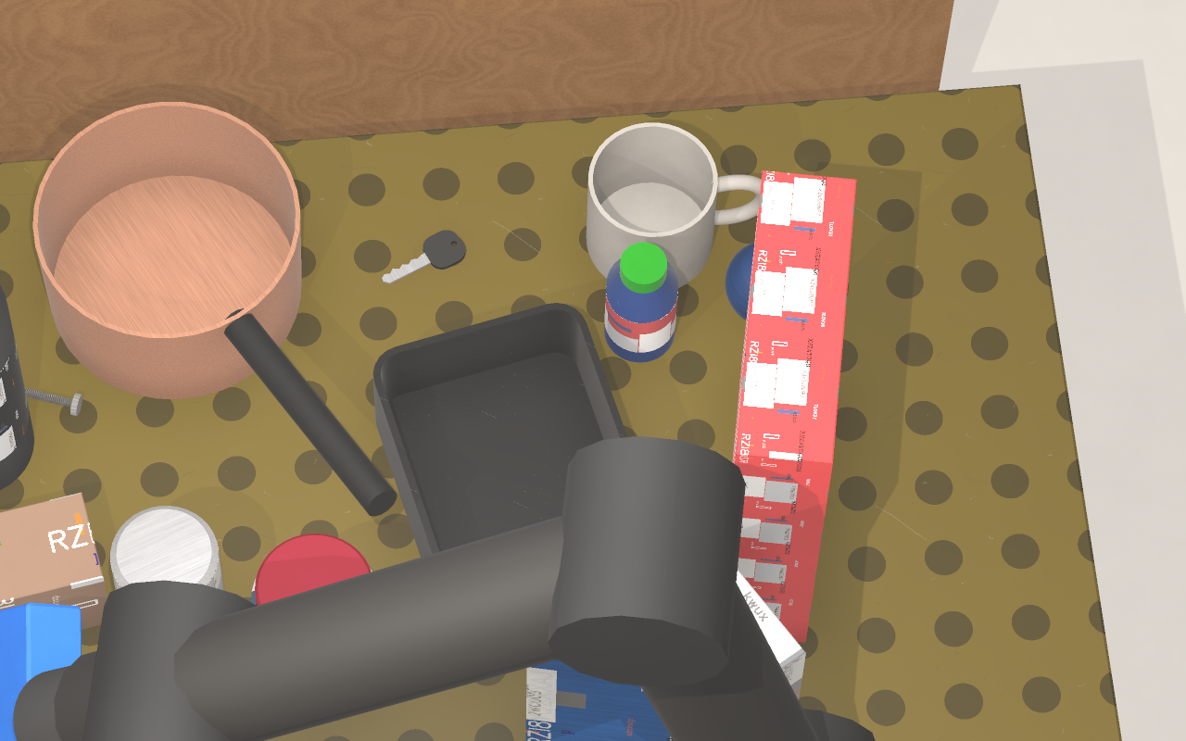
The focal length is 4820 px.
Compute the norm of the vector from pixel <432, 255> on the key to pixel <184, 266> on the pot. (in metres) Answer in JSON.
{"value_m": 0.16}
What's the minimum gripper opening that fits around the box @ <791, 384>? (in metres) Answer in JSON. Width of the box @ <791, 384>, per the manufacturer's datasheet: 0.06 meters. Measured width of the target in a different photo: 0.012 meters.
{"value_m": 0.06}
